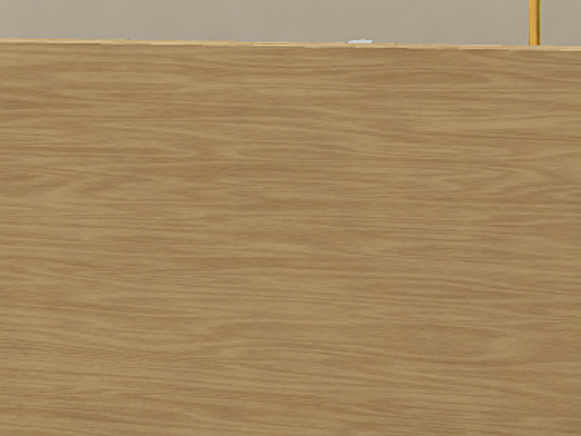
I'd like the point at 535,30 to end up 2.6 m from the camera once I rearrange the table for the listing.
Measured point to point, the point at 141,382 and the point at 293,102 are 0.3 m apart.
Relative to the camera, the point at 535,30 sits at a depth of 1.9 m.
